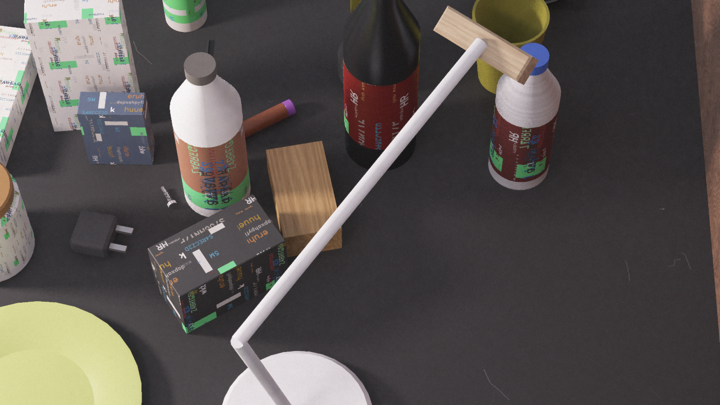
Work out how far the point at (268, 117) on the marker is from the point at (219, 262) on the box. 0.23 m
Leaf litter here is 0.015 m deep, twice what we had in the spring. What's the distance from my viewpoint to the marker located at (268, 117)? 1.73 m
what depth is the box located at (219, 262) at 1.57 m
